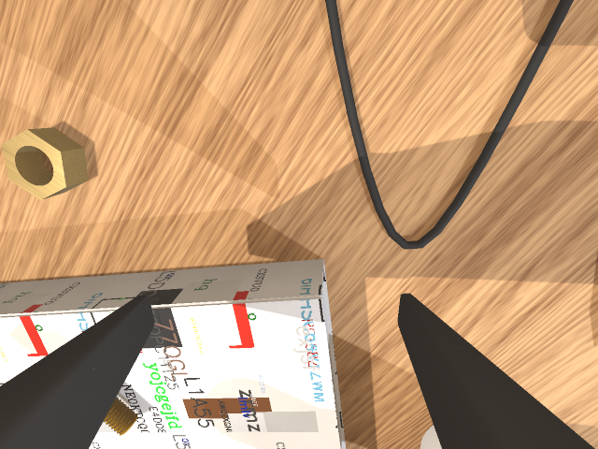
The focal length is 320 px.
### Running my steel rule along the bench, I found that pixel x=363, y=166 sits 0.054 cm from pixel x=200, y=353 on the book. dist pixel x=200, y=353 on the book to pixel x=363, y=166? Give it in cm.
About 10.4 cm, going by the photo. Is 0.054 cm a typo?

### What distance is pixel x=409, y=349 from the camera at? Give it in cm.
9.8 cm

